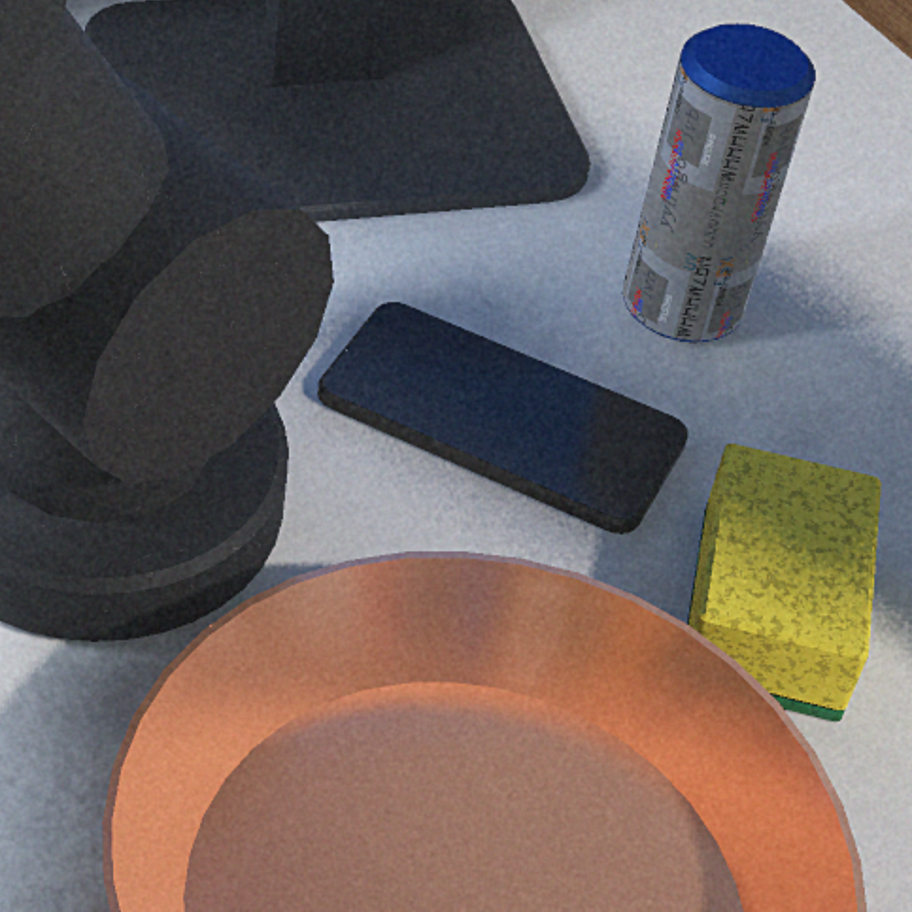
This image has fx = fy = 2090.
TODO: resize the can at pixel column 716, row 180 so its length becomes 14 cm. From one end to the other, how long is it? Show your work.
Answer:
Depth ≈ 86.0 cm
Edges: (670, 338), (759, 28)
Apparent size = √((759 - 670)² + (338 - 28)²) = 323 px
Physical size = depth · apparent size / focal length = 86.0 · 323 / 2090 = 13.3 cm
